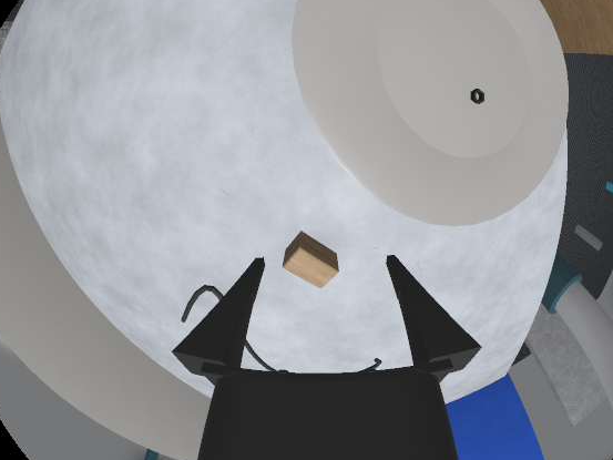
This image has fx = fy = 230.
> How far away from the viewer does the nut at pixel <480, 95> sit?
roughly 4.4 in
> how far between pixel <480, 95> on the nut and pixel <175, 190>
roughly 9.4 in
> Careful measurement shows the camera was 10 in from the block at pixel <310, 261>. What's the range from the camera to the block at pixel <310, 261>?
10 in
